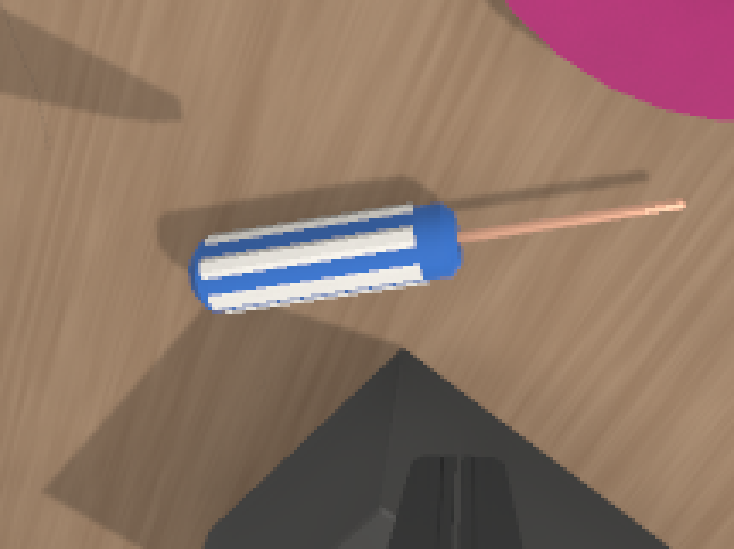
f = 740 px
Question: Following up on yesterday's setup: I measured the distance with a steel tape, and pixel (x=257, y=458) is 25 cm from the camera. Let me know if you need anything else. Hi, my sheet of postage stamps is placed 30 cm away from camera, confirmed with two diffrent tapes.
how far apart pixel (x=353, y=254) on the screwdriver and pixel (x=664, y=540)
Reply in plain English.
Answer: Measured point to point, pixel (x=353, y=254) on the screwdriver and pixel (x=664, y=540) are 15.6 cm apart.

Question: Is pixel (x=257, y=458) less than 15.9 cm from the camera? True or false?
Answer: False

